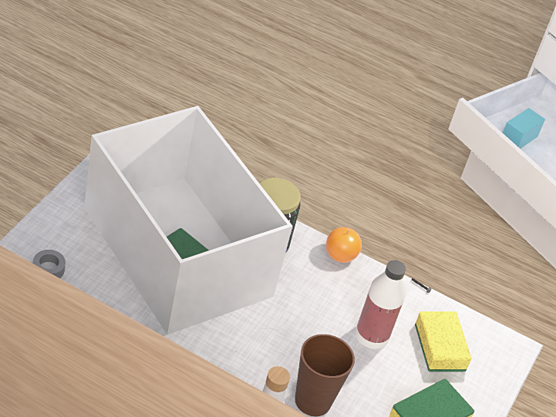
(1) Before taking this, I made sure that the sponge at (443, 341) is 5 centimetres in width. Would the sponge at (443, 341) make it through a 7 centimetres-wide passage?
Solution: Yes.
